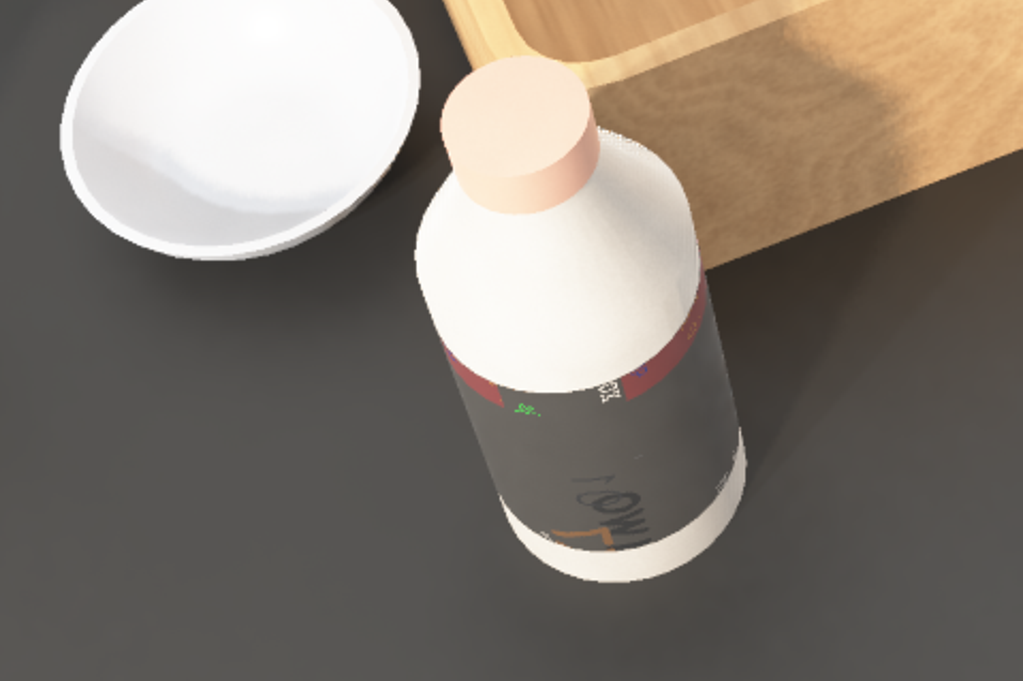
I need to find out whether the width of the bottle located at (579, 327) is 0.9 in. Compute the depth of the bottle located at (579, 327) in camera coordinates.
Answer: approx. 22.9 in
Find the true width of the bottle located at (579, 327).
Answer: approx. 2.2 in
